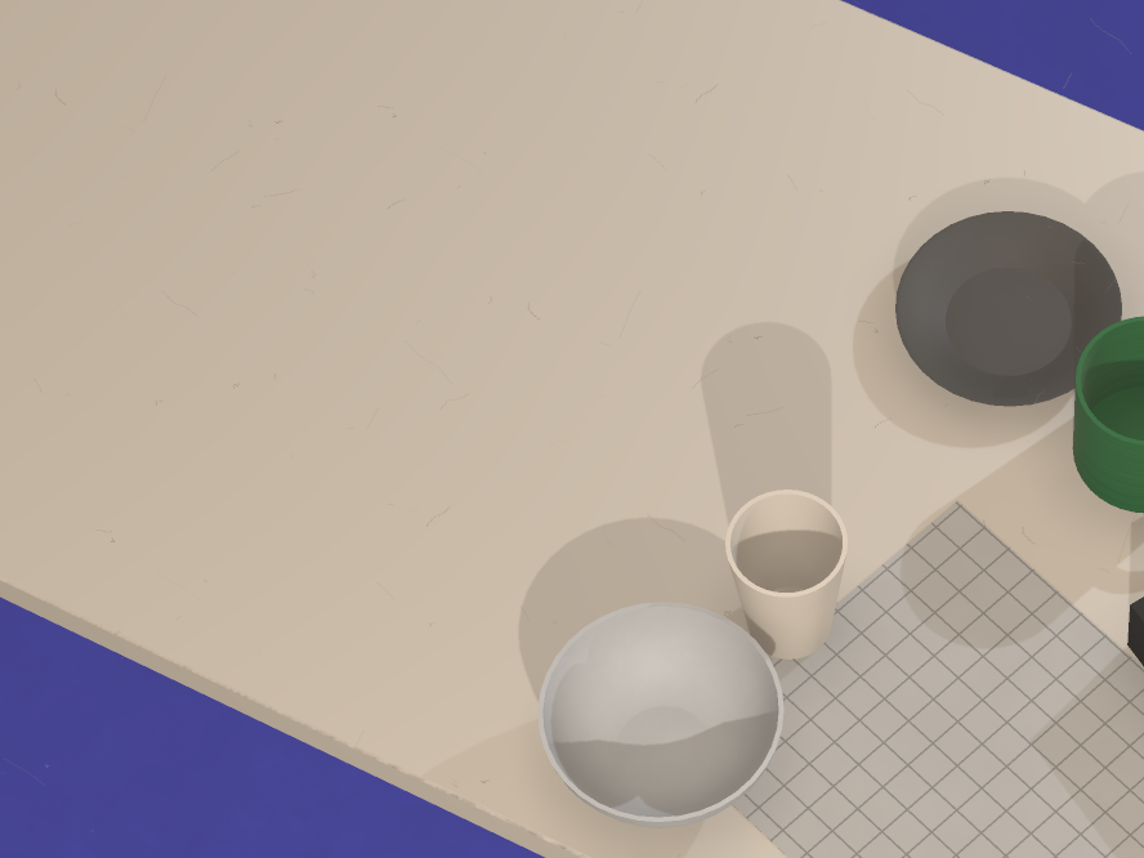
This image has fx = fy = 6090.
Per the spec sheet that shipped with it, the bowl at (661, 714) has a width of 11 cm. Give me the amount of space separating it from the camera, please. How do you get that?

Actual span ≈ 11.0 cm, as given
Edge pixels: (539, 715), (782, 715)
Apparent span = 782 - 539 = 243 px
Depth = focal length * actual span / apparent span = 6090 * 11.0 / 243 = 275.7 cm
